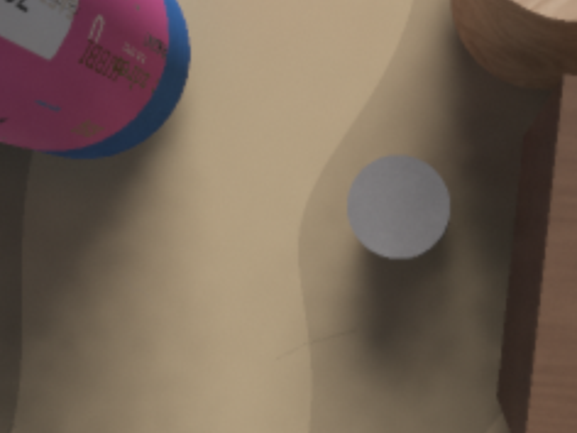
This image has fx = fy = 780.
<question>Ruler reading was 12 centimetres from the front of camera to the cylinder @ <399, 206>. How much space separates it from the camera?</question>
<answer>12 centimetres</answer>
